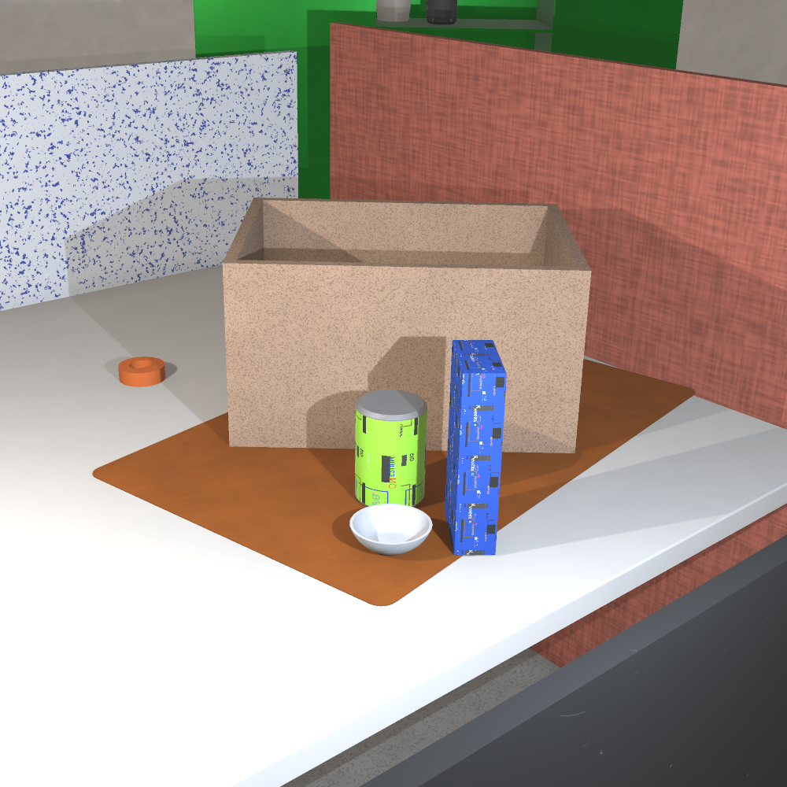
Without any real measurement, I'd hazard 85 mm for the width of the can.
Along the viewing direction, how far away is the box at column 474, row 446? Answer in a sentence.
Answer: Seen from the camera, the box at column 474, row 446 lies at a depth of 1093 mm.
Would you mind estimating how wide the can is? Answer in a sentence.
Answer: The can measures 72 mm across.
